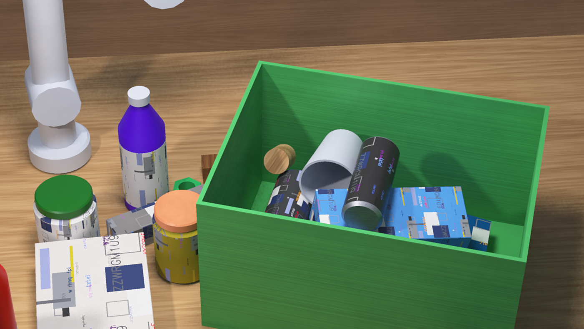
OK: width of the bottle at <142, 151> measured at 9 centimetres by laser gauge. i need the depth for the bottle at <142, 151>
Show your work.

True span = 9.0 cm (given)
Edge pixels: (119, 149), (166, 145)
Span in the image = √((166 - 119)² + (149 - 145)²) = 47 px
Focal length ≈ 1300 px
Depth = focal length · true span / span in the image = 1300 · 9.0 / 47 = 248.9 cm
